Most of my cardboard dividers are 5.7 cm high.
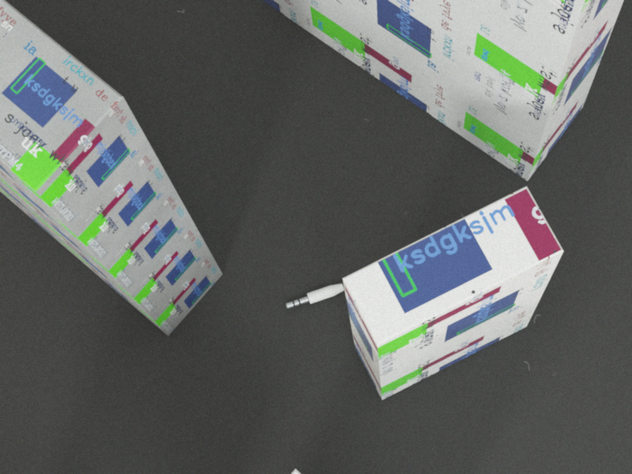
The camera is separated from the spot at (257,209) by 80.3 cm.
